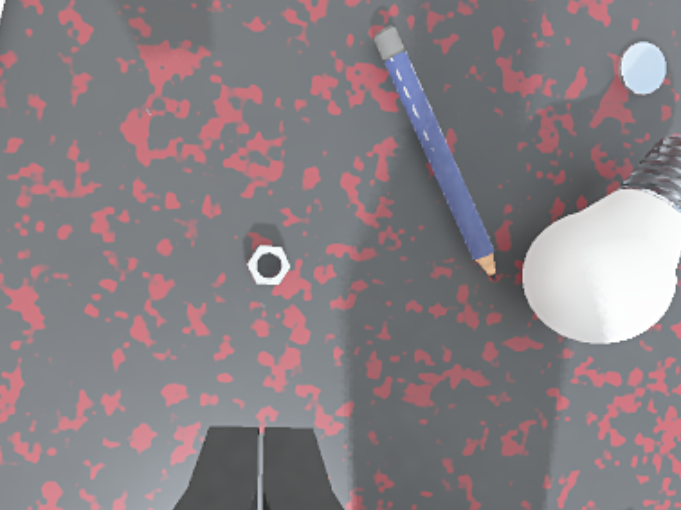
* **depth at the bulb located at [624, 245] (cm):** 18.5
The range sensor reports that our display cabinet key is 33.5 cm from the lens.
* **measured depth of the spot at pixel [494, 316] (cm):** 22.1
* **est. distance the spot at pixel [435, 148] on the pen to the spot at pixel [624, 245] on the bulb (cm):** 6.6
